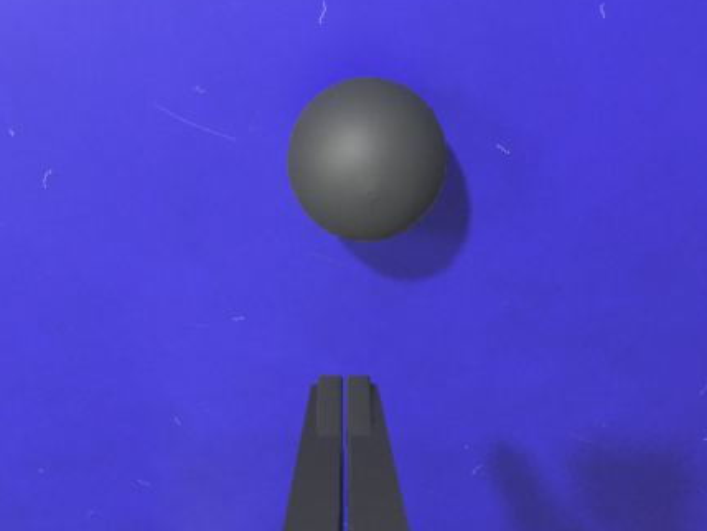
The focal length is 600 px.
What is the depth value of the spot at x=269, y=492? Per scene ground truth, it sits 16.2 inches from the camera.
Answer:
16.2 inches
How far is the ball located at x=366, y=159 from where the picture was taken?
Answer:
Around 8.8 inches
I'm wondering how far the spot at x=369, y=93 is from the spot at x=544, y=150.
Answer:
Around 4.1 inches
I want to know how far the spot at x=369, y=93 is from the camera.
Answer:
Around 9.1 inches
